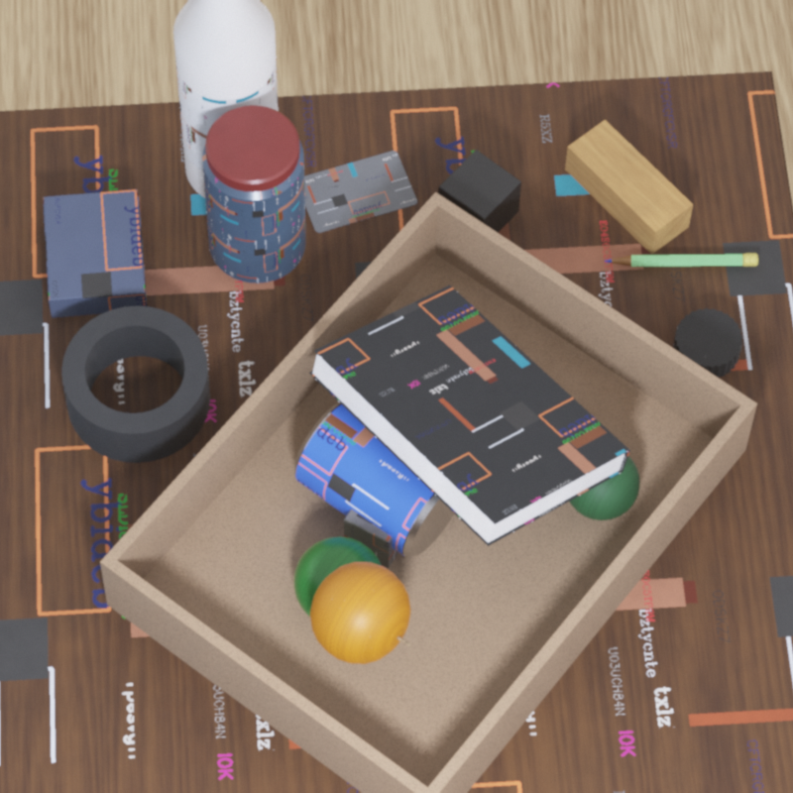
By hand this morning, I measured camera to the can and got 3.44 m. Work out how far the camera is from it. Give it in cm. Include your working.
Distance from the camera = 344.0 cm (as stated)
No estimate is needed, so the answer is 344.0 cm.
